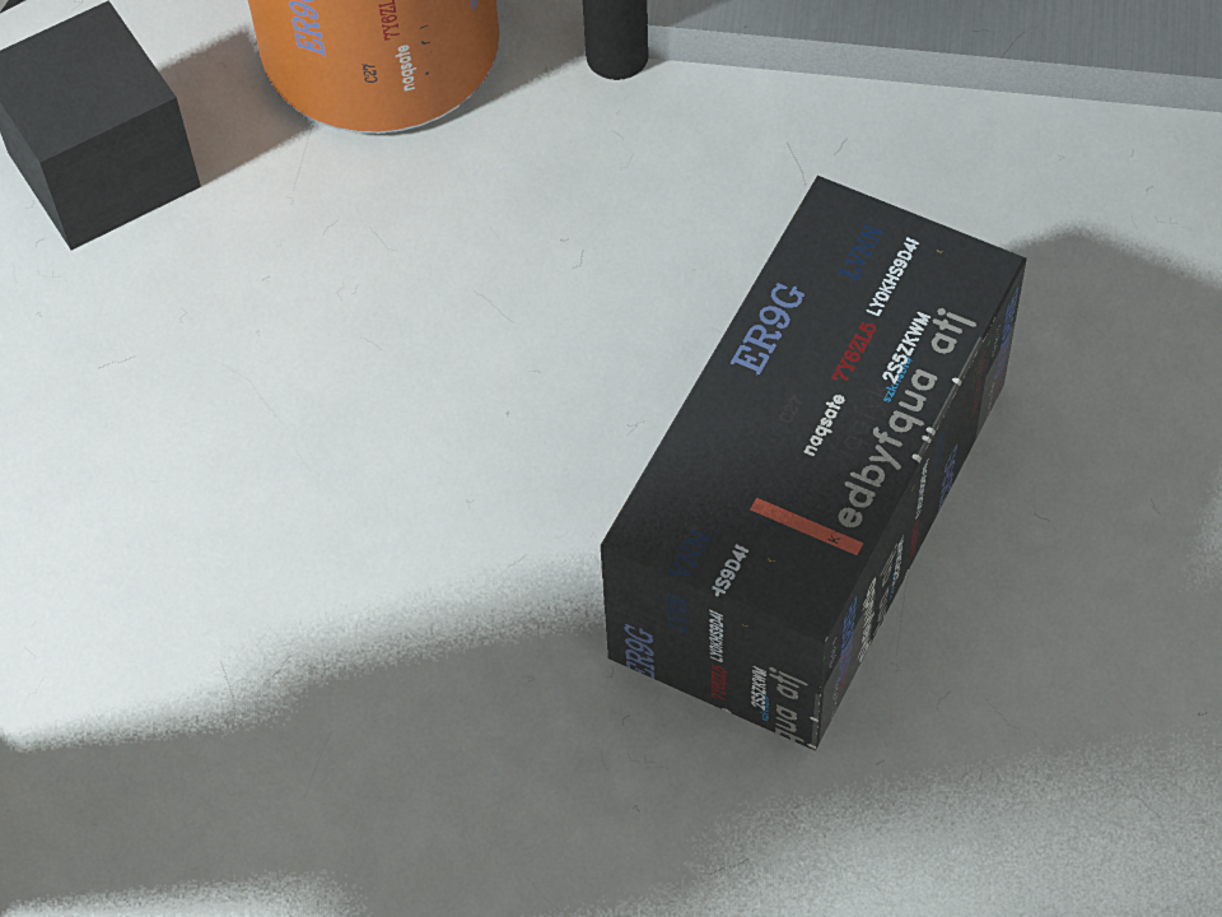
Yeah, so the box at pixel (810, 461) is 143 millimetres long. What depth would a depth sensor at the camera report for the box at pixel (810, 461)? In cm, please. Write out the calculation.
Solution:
True size = 14.3 cm (as stated)
Edge pixels: (685, 692), (928, 220)
Apparent size = sqrt((928 - 685)**2 + (692 - 220)**2) = 531 px
Focal length ~ 2660 px
Distance = focal length * true size / apparent size = 2660 * 14.3 / 531 = 71.6 cm
